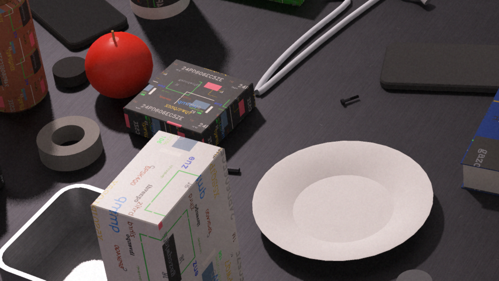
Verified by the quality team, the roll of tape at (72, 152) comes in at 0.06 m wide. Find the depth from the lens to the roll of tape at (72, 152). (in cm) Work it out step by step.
Actual size ≈ 6.0 cm (from the question)
Edge pixels: (38, 150), (101, 136)
Size in the image = √((101 - 38)² + (150 - 136)²) = 65 px
Focal length ≈ 1520 px
Distance from the camera = focal length · actual size / size in the image = 1520 · 6.0 / 65 = 140.3 cm
